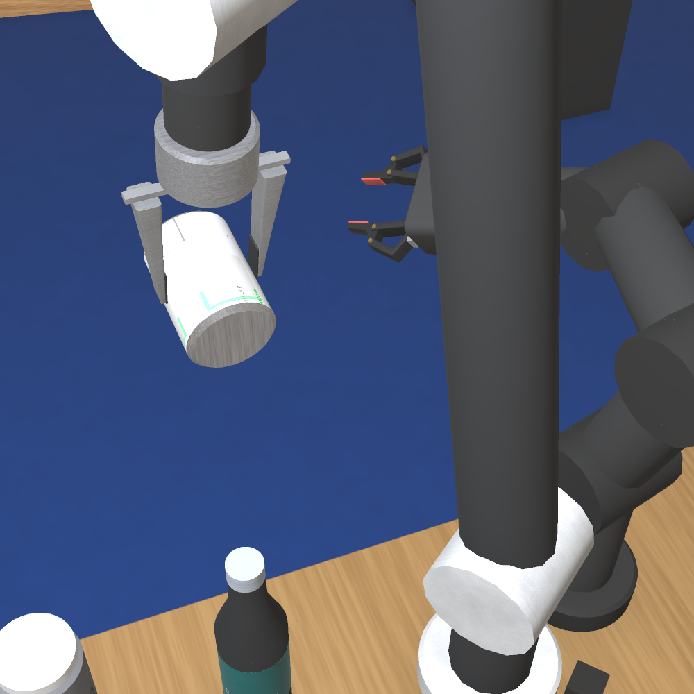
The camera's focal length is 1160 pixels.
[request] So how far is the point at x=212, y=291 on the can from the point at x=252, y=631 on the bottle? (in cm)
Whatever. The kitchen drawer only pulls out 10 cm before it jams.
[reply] 26.8 cm.
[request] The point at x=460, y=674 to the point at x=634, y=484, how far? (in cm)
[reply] 23.3 cm.
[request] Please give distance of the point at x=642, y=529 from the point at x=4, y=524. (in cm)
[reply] 126 cm.
